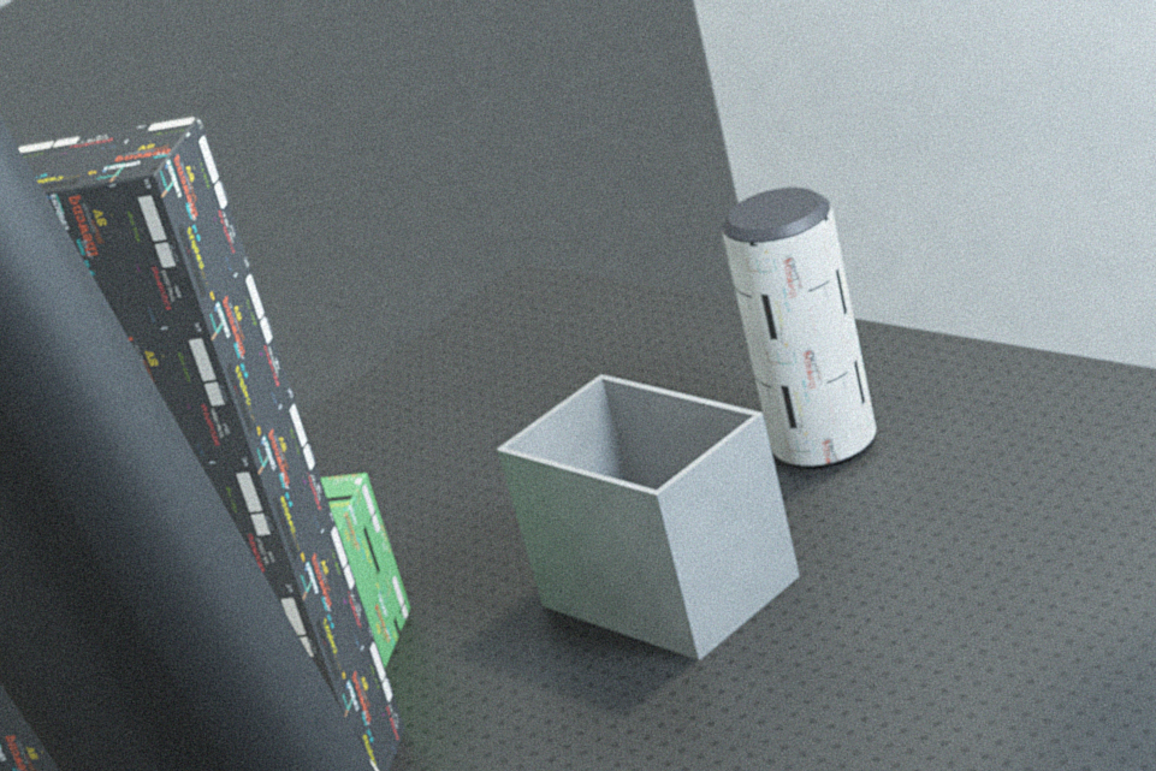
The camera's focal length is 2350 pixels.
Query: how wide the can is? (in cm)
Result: 5.2 cm
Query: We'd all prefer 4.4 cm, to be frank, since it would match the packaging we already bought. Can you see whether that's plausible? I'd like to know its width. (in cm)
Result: 5.2 cm
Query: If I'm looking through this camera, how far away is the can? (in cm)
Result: 113.1 cm
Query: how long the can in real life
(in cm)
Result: 14 cm
